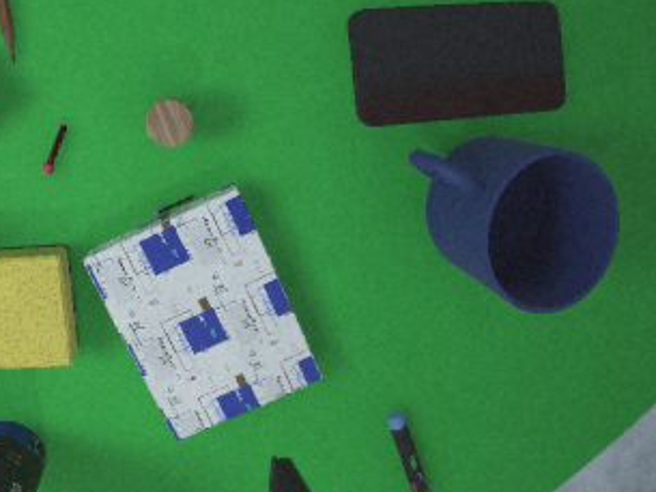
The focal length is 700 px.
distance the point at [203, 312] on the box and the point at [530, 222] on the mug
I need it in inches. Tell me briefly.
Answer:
Somewhere around 9 inches.
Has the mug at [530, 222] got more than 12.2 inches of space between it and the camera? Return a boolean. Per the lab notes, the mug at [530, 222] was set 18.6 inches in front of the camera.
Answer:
True.
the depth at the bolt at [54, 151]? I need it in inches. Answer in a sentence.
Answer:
The camera is 15.4 inches from the bolt at [54, 151].
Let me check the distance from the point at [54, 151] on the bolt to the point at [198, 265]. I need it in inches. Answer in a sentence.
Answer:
I get 4.4 inches.
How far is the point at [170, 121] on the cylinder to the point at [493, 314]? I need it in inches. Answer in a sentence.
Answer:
I get 10.2 inches.
